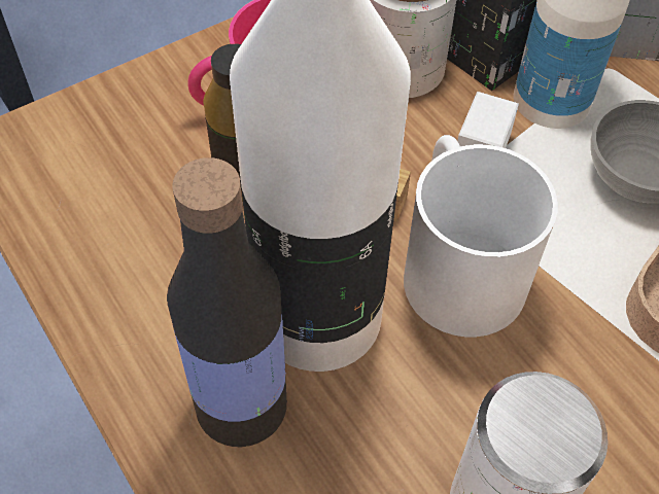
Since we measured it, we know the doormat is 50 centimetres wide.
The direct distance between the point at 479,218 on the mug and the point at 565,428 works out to 22.6 centimetres.
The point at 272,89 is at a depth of 40.8 centimetres.
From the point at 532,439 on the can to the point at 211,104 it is 31.2 centimetres.
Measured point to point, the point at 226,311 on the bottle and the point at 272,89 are 11.4 centimetres apart.
